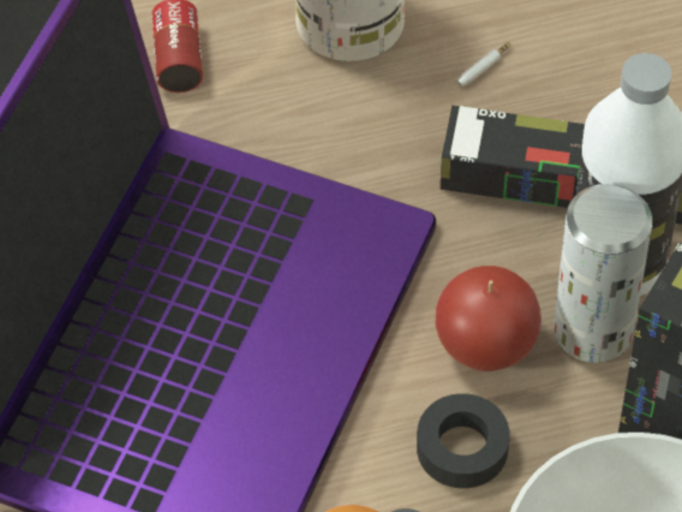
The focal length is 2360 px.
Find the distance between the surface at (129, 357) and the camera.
1.54 m
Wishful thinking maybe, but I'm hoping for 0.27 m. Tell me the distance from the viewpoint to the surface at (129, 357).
1.54 m
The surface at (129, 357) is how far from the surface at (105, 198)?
0.11 m
